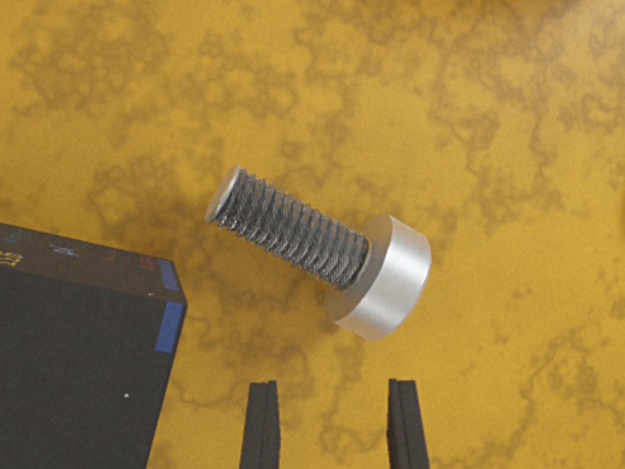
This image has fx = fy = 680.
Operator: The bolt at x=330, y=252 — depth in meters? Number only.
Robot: 0.202
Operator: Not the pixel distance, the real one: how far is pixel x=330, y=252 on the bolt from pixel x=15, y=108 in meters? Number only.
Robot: 0.103
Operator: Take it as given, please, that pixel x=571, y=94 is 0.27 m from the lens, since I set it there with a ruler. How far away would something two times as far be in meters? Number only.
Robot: 0.54
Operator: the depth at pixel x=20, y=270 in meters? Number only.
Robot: 0.158
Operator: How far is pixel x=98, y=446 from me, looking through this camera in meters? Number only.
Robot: 0.165
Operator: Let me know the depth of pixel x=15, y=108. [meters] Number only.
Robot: 0.22
